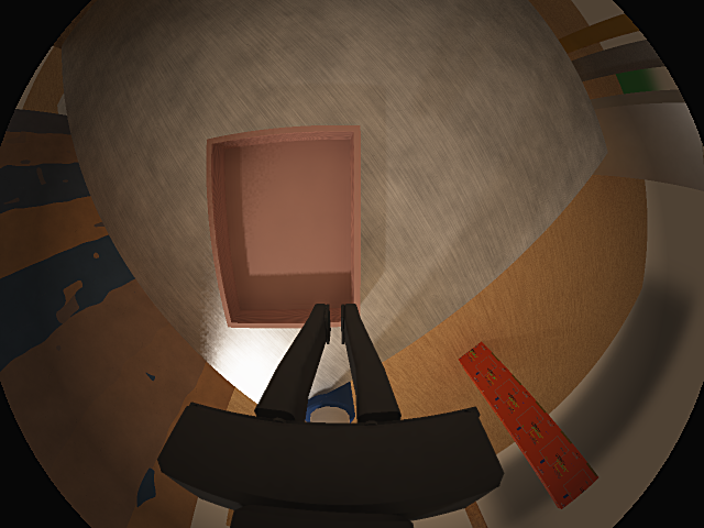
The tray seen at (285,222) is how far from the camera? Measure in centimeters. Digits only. 25.5
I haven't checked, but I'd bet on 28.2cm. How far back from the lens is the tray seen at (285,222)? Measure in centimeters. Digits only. 25.5
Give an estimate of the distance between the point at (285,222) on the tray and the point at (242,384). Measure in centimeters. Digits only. 28.1
